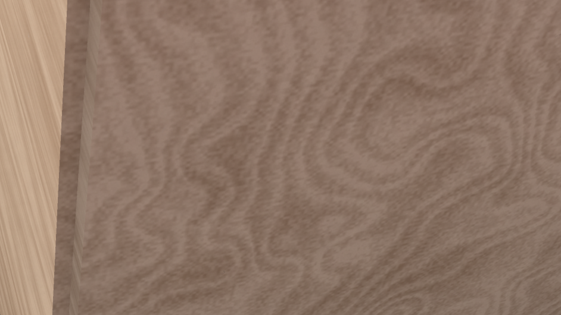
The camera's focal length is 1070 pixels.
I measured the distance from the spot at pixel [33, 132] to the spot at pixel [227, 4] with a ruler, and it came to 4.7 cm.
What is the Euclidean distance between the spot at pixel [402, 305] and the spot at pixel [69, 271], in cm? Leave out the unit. 6.5
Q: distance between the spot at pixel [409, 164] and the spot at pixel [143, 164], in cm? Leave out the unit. 4.3
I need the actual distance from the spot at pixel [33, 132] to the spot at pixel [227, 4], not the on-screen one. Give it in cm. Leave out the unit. 4.7
